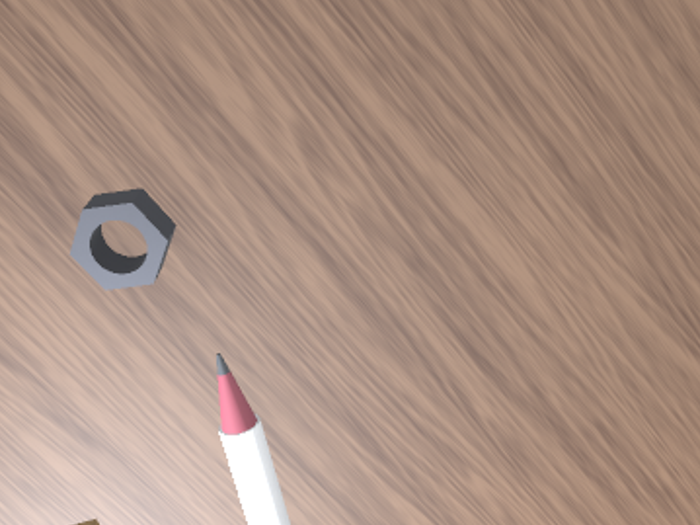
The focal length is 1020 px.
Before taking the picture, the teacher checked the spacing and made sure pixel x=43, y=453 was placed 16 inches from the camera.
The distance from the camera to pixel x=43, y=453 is 16 inches.
